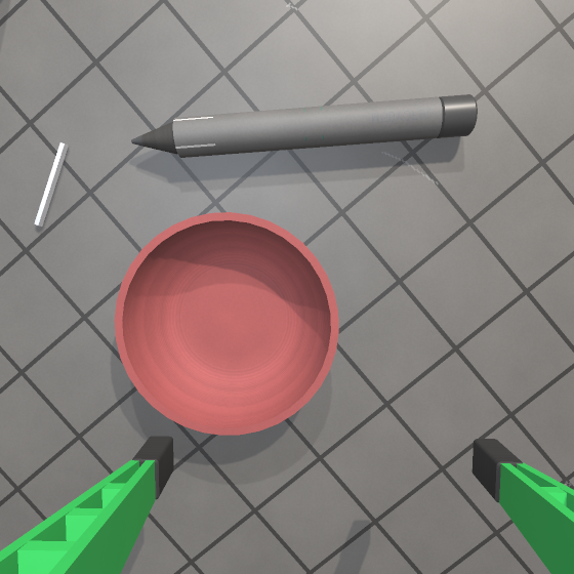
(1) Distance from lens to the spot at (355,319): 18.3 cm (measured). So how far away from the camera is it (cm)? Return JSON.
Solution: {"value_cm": 18.3}
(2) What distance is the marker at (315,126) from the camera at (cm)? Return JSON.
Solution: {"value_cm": 16.2}
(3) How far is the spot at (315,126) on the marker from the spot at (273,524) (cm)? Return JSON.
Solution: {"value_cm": 17.3}
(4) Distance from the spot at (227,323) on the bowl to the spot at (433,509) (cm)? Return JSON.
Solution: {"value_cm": 12.5}
